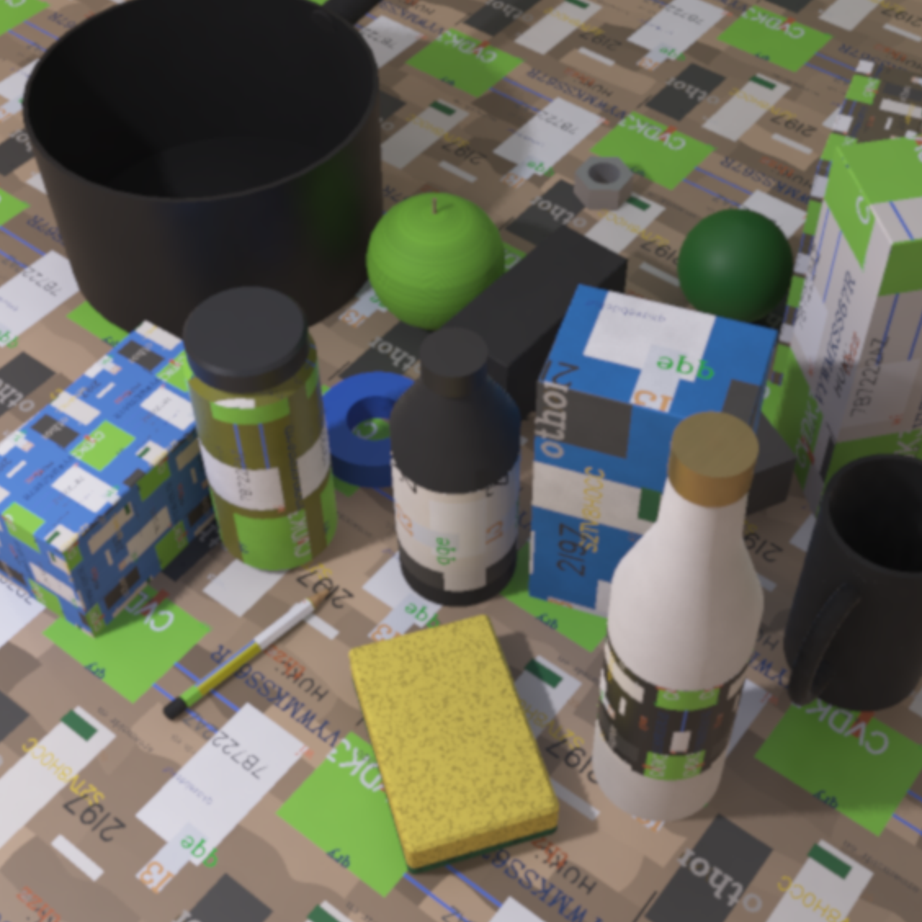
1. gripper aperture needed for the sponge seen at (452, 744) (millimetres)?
71 mm
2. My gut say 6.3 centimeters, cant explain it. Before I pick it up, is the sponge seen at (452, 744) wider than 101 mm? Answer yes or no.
No.
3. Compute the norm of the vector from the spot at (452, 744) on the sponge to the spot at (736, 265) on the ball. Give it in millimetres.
About 321 mm apart.
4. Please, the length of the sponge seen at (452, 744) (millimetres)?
It's 110 mm long.
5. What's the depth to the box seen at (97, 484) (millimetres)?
707 mm.
